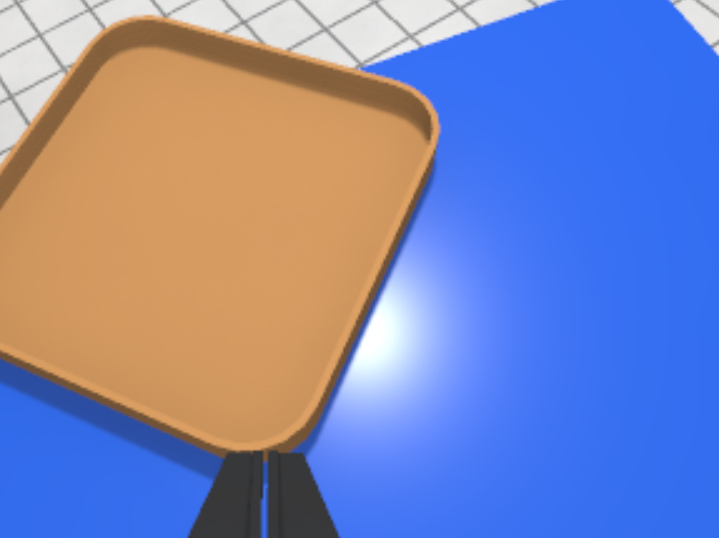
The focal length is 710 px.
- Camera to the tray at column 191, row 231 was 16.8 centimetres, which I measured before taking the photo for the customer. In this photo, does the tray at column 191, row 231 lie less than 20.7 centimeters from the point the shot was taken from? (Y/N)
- Y.
